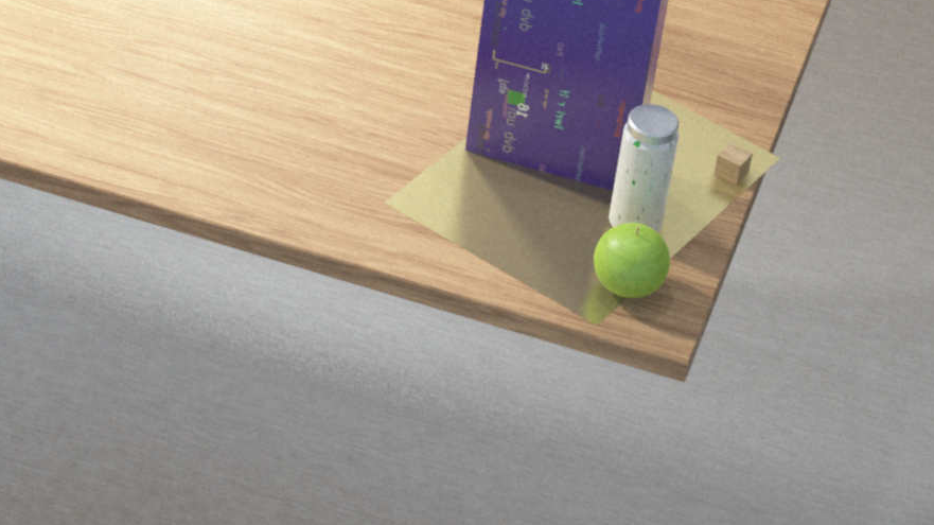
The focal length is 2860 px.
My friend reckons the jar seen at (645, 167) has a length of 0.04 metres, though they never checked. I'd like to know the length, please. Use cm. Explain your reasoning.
Distance ~ 310.6 cm
Edges: (636, 221), (656, 105)
Apparent size = sqrt((656 - 636)**2 + (221 - 105)**2) = 118 px
Physical size = distance * apparent size / focal length = 310.6 * 118 / 2860 = 12.8 cm
